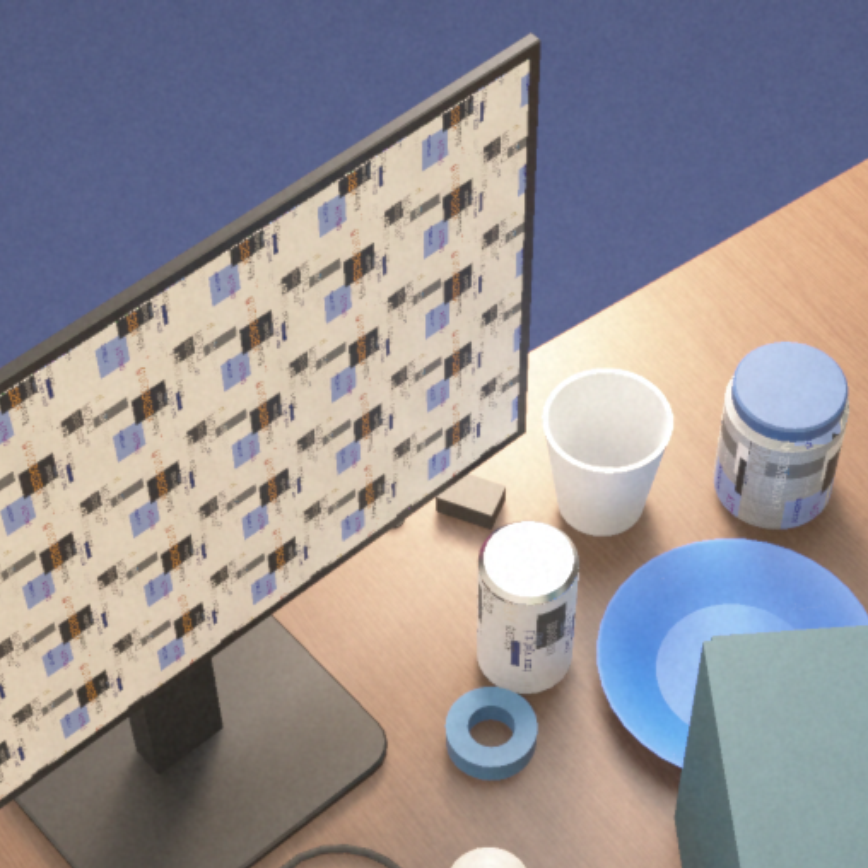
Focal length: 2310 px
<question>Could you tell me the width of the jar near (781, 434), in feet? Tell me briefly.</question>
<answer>0.3 feet wide.</answer>
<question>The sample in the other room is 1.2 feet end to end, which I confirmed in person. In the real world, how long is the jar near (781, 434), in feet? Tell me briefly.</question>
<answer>It's about 0.4 feet long.</answer>
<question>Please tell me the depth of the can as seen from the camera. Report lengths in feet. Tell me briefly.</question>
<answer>The camera is 4.9 feet from the can.</answer>
